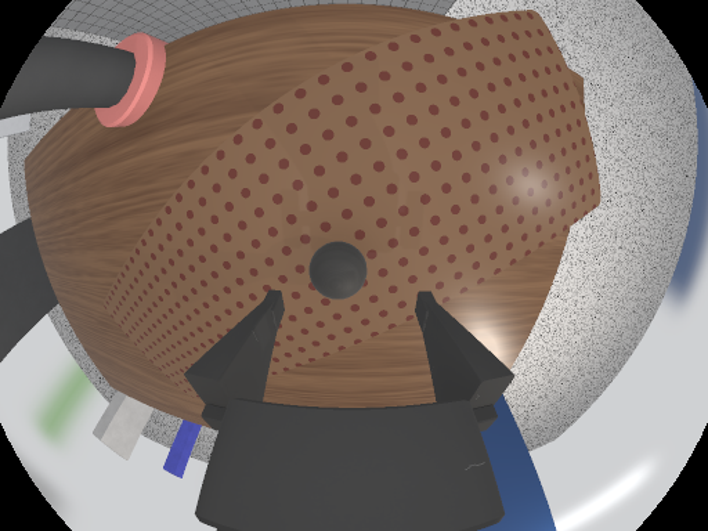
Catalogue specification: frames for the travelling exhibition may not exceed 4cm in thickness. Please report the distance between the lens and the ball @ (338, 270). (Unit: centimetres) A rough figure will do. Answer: 14cm
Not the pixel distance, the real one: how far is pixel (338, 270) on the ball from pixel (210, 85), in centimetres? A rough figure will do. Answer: 17cm
